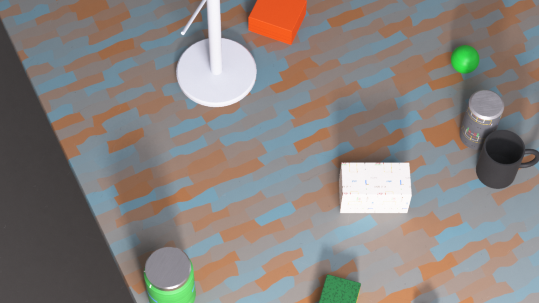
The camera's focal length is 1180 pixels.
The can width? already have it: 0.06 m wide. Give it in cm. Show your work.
Physical size = 6.0 cm, as given
So the width is 6.0 cm.
